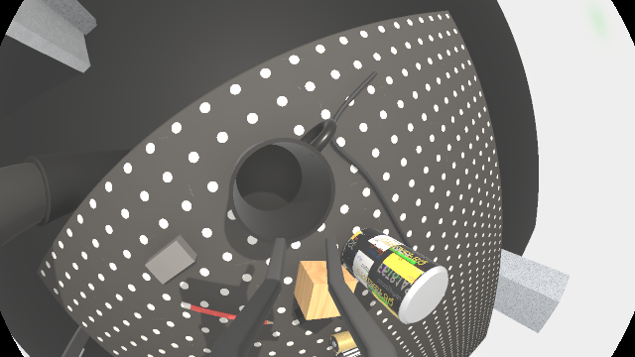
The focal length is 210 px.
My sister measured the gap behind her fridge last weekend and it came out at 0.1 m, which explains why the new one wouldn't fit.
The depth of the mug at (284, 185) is 0.22 m.
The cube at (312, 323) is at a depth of 0.23 m.
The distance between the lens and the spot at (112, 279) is 0.16 m.
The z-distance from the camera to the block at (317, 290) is 0.2 m.
